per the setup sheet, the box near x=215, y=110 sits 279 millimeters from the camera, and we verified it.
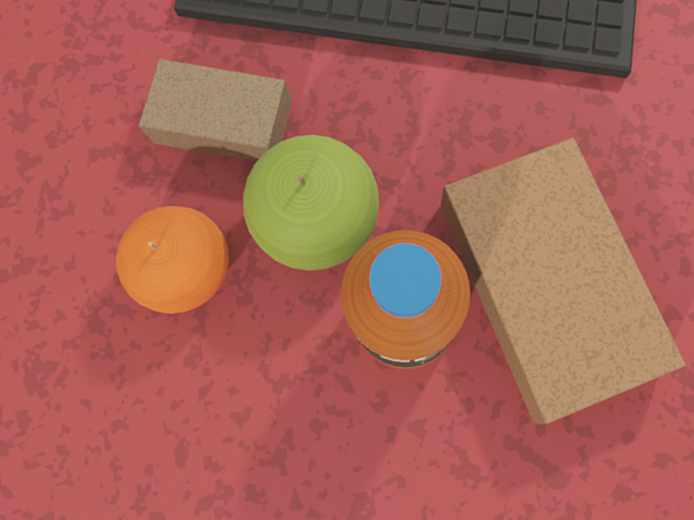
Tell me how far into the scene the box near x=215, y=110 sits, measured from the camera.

279 millimeters

